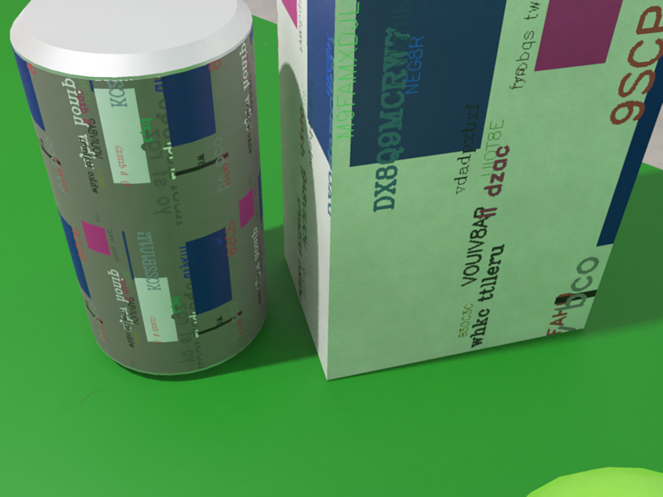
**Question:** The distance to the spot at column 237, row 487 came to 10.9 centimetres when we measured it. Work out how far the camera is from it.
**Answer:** 10.9 centimetres

